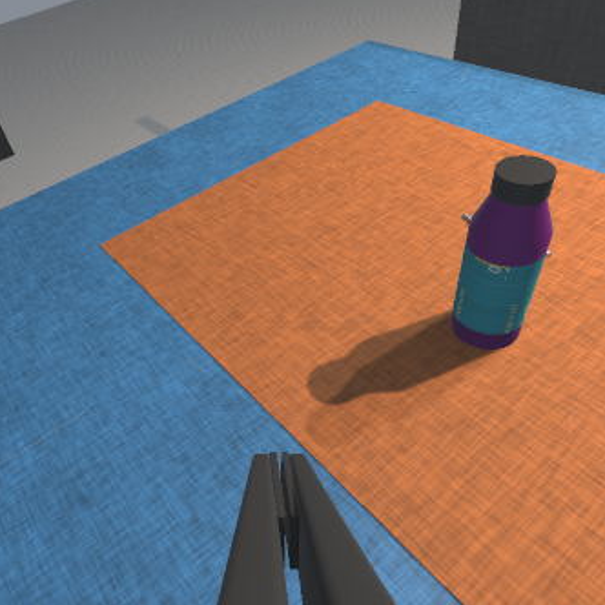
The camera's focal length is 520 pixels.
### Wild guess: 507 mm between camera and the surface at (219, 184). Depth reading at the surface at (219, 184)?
About 546 mm

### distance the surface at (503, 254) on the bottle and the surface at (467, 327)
About 67 mm

